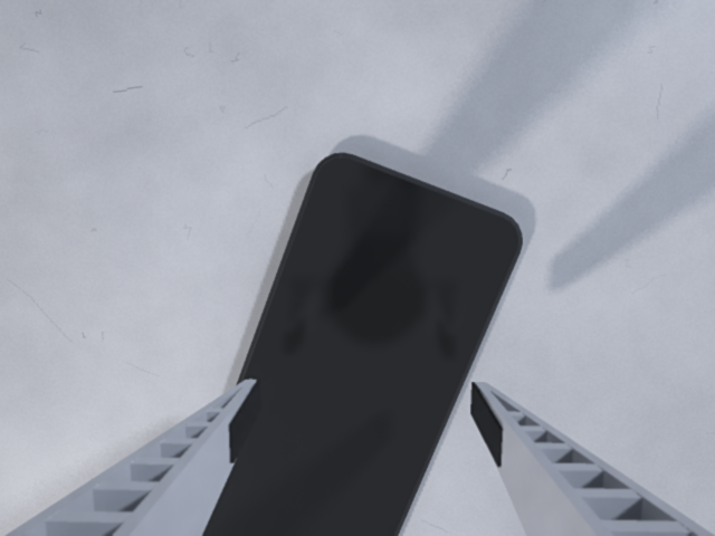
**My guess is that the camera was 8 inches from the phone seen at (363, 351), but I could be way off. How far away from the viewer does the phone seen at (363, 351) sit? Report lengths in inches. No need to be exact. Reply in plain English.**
Measured from the camera, the phone seen at (363, 351) is 6 inches away.

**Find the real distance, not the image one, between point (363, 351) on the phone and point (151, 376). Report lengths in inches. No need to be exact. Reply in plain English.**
Taking depth into account, point (363, 351) on the phone and point (151, 376) are 3 inches apart.

